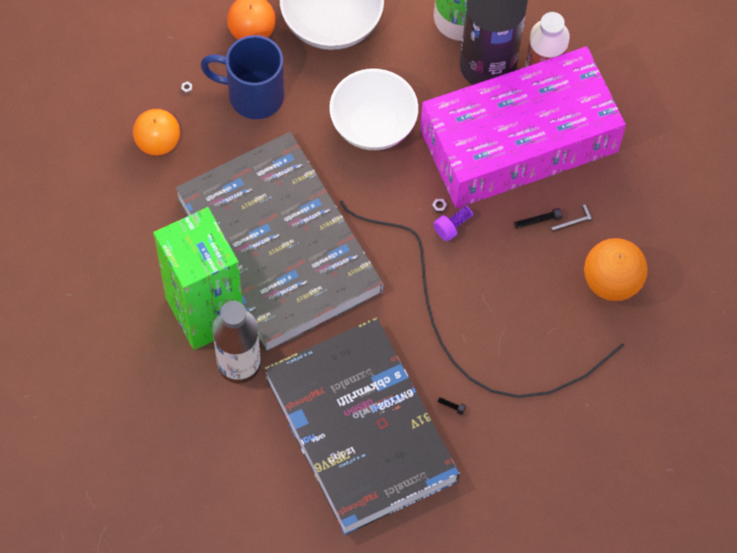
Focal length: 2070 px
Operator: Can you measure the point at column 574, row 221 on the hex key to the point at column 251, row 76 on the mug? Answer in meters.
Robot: Around 0.47 metres.
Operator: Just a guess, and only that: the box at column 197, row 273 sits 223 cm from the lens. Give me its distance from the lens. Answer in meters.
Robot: Around 2.41 metres.
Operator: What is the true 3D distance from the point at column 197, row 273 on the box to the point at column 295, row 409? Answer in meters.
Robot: Around 0.23 metres.
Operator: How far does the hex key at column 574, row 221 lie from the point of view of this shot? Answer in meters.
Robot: Around 2.66 metres.
